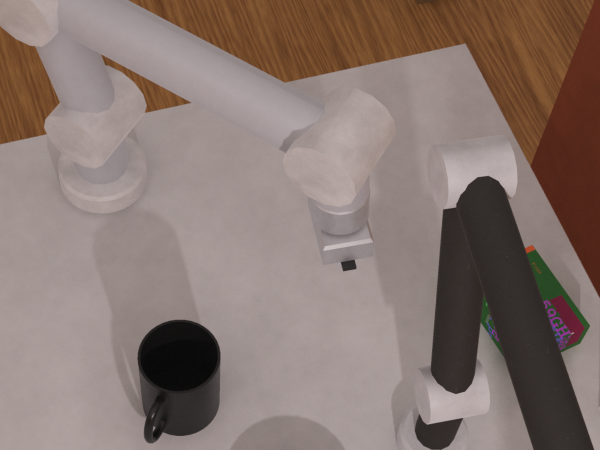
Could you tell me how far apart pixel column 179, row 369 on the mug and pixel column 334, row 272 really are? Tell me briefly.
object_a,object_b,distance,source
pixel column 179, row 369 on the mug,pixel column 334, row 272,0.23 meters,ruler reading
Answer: That's given as 0.23 meters.
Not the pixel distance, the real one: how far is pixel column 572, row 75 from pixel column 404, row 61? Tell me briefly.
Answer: Straight line: 0.33 meters.
